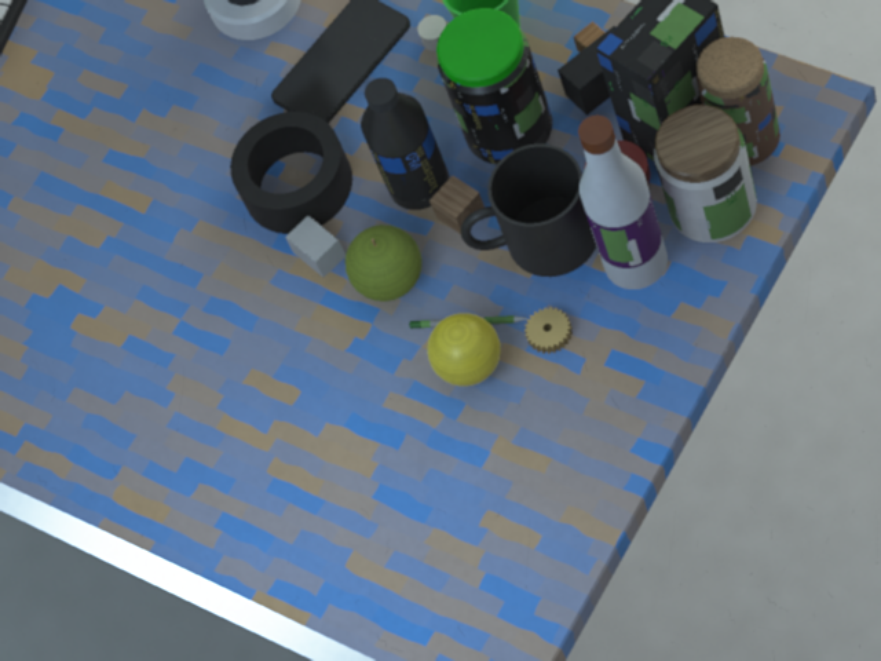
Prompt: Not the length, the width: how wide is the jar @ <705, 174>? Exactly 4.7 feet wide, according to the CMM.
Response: That 4.7 feet doesn't fit this picture. I'd estimate 0.3 feet.

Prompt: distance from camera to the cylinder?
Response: 8.9 feet

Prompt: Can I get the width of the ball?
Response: 0.2 feet

